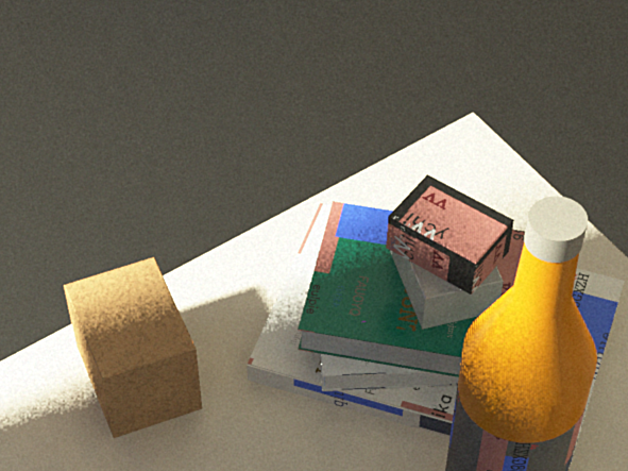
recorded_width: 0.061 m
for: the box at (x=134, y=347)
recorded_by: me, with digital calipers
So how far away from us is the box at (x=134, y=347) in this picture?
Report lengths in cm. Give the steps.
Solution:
Physical span ≈ 6.1 cm (as stated)
Edges: (84, 363), (186, 329)
Span in pixels = √((186 - 84)² + (363 - 329)²) = 108 px
Focal length ≈ 1510 px
Distance = focal length · physical span / span in pixels = 1510 · 6.1 / 108 = 85.3 cm
